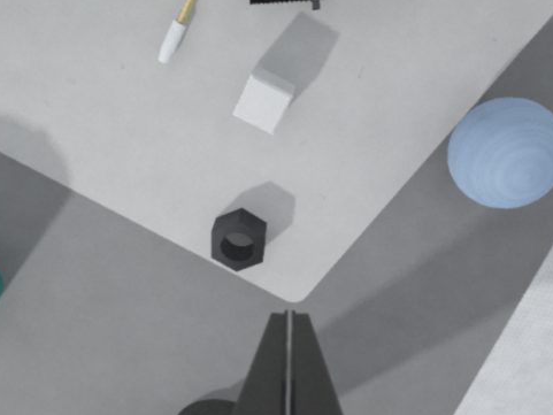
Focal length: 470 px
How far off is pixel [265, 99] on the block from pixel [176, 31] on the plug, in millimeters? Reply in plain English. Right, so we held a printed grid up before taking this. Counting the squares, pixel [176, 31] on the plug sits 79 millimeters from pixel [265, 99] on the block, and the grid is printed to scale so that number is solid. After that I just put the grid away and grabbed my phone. The segment joining pixel [176, 31] on the plug and pixel [265, 99] on the block has a length of 79 mm.
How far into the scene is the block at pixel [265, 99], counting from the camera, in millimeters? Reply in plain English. Seen from the camera, the block at pixel [265, 99] lies at a depth of 335 mm.
